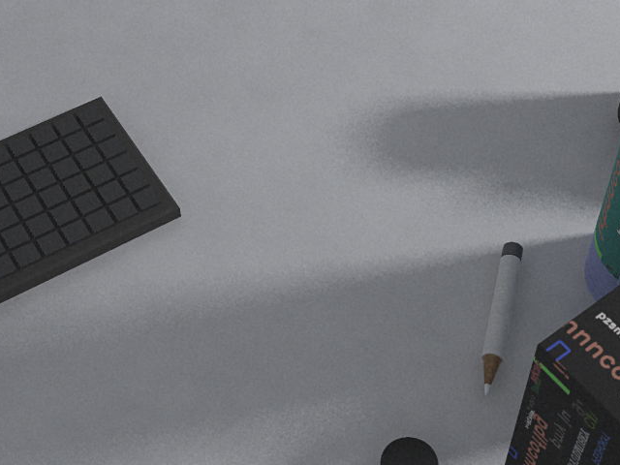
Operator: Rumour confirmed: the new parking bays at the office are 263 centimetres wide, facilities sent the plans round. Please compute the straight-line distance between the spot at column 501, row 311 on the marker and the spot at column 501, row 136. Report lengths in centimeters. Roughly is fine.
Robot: ~17 centimetres.
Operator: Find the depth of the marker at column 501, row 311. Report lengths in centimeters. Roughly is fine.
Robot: ~84 centimetres.
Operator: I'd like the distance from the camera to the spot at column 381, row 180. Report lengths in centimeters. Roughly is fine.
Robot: ~92 centimetres.
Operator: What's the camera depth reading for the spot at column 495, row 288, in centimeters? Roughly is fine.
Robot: ~85 centimetres.
